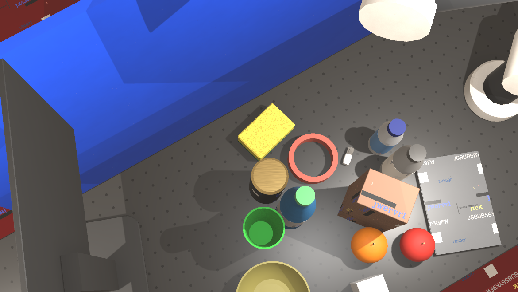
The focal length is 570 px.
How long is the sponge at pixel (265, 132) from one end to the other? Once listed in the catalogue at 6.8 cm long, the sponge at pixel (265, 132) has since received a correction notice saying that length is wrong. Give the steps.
Distance ≈ 110.8 cm
Opposite edges: (247, 150), (284, 114)
Apparent size = √((284 − 247)² + (150 − 114)²) = 52 px
Real size = distance × apparent size ÷ focal length = 110.8 × 52 ÷ 570 = 10.1 cm
